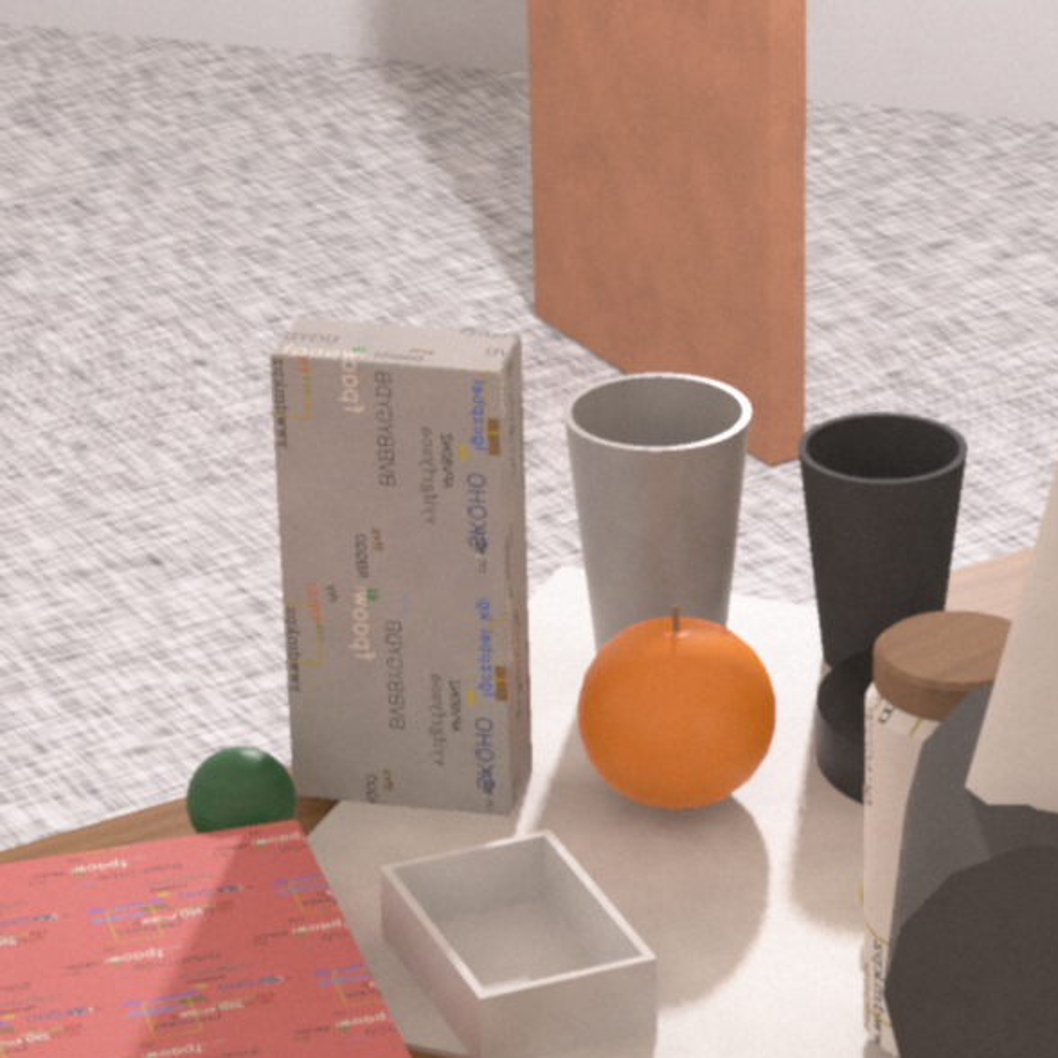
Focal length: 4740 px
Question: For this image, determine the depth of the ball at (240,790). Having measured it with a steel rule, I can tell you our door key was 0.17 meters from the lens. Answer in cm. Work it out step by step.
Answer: True span ≈ 3.7 cm
Opposite edges: (188, 794), (291, 778)
Apparent span = √((291 − 188)² + (794 − 778)²) = 104 px
Distance from the camera = focal length × true span ÷ apparent span = 4740 × 3.7 ÷ 104 = 168.6 cm
